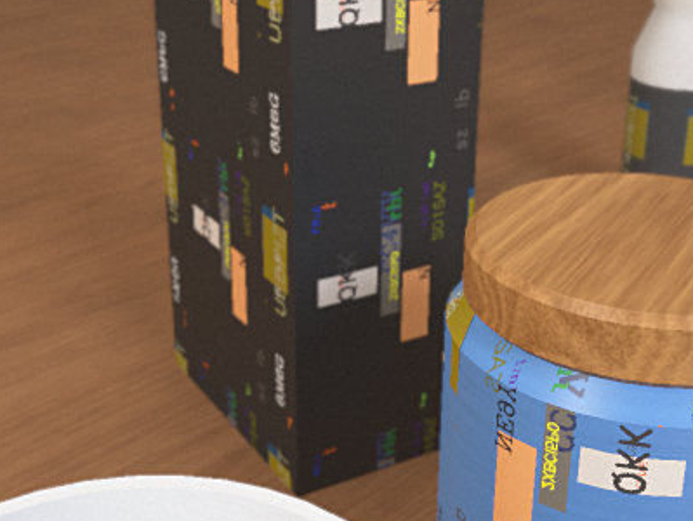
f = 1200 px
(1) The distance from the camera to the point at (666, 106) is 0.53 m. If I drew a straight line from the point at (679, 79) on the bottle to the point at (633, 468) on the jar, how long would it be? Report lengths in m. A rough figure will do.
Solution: 0.34 m
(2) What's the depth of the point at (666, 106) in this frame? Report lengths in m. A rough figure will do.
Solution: 0.53 m
